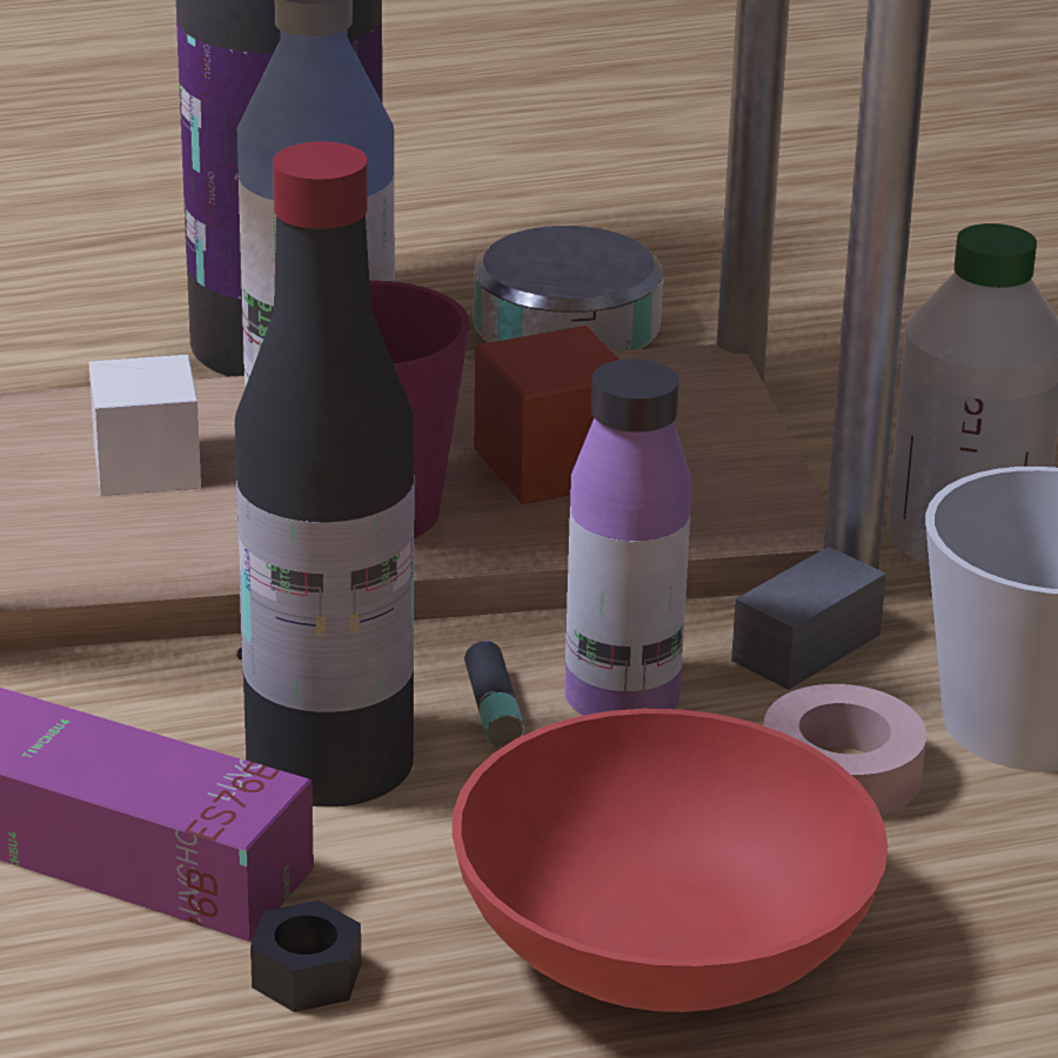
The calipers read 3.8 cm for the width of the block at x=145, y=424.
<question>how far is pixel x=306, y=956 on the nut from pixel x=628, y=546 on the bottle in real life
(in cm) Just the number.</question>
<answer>18</answer>
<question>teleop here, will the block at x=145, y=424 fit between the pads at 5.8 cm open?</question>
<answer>yes</answer>
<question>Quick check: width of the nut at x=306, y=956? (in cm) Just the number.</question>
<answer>3.2</answer>
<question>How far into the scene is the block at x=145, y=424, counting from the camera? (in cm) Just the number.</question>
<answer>107.1</answer>
